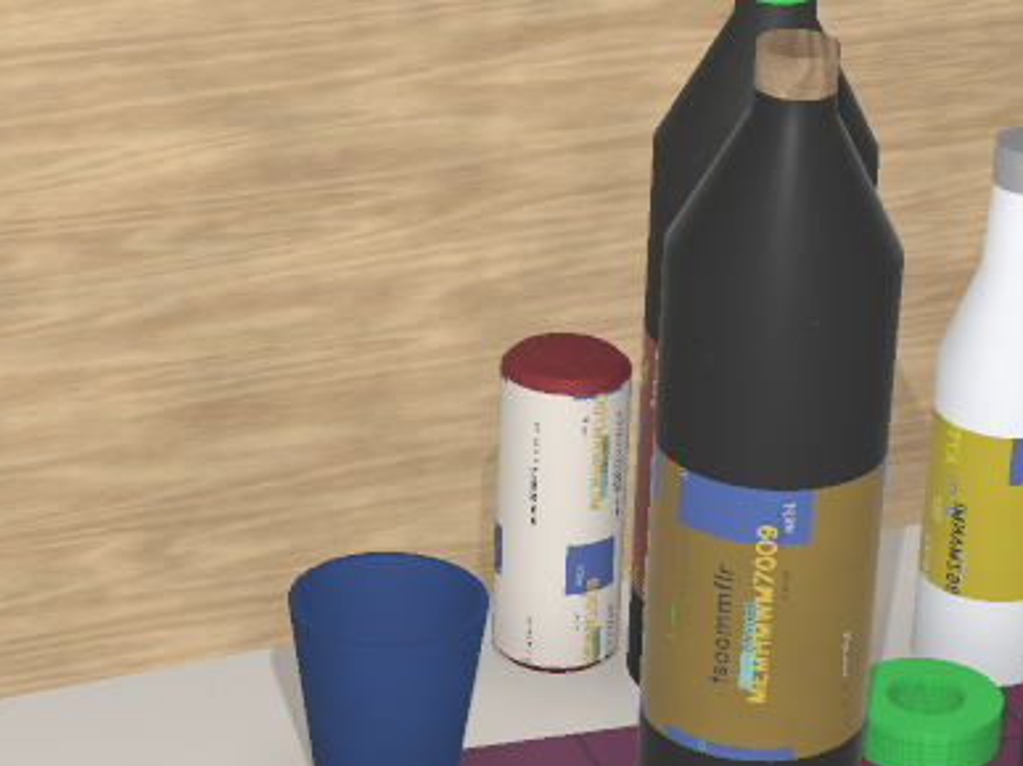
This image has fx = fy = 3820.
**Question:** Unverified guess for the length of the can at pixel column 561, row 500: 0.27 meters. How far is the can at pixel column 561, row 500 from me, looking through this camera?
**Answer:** 1.53 meters

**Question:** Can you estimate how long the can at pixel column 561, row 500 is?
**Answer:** 0.14 meters

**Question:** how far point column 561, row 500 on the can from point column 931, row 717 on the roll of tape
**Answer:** 0.17 meters

